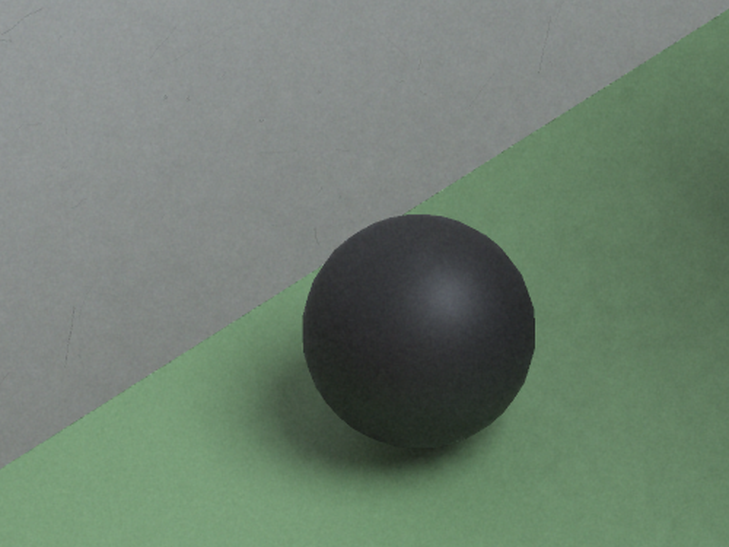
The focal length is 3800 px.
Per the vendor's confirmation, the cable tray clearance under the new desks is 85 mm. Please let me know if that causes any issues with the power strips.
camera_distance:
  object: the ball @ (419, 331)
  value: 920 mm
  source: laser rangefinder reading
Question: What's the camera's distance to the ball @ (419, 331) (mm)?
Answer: 920 mm

